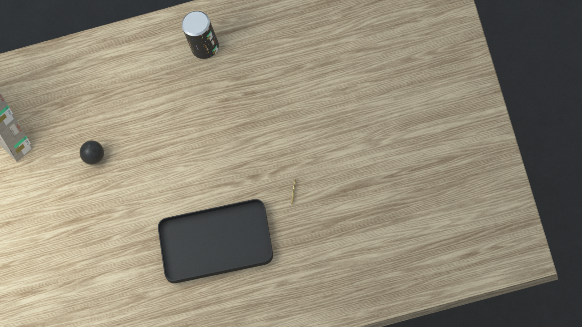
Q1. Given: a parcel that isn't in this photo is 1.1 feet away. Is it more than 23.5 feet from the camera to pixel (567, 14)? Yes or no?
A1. No

